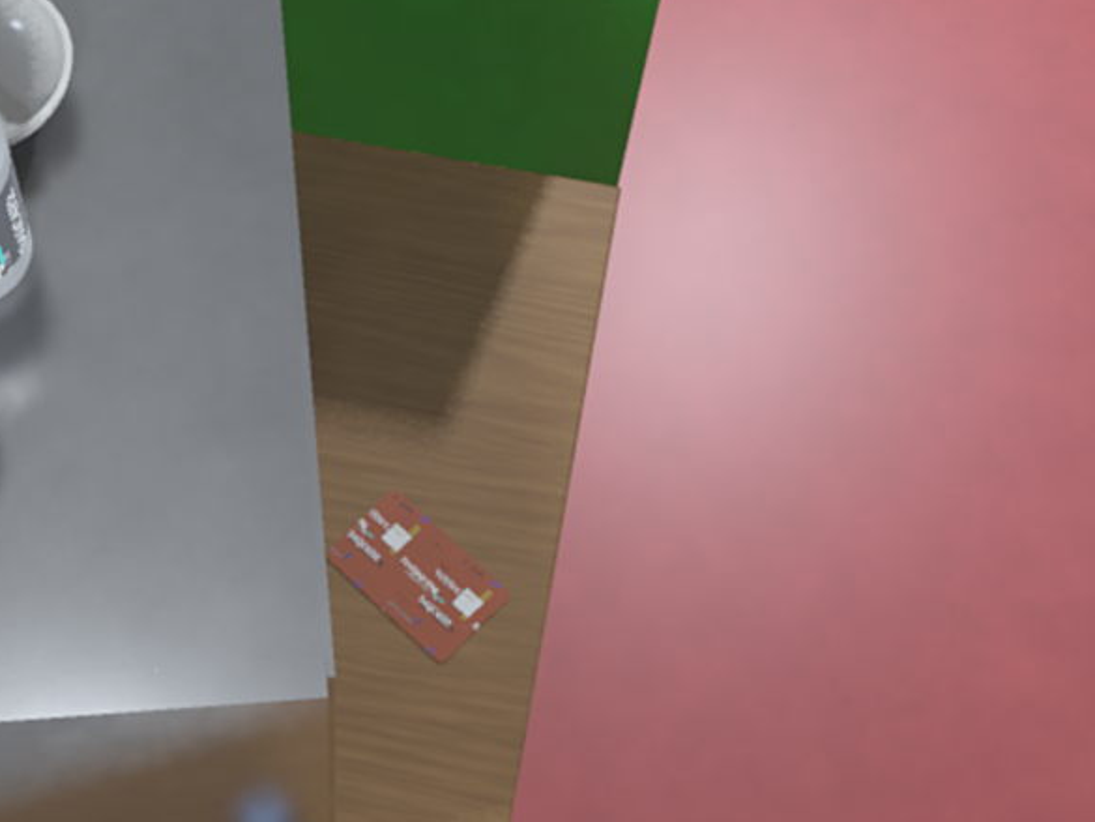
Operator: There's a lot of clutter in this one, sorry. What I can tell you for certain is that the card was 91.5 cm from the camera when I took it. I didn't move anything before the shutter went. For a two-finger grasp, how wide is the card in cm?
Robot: 4 cm
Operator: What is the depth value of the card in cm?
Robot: 91.5 cm
